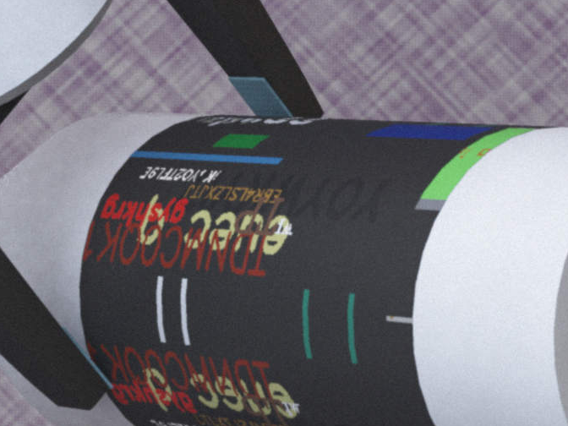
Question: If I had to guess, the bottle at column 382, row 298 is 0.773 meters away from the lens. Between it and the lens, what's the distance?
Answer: around 0.779 meters

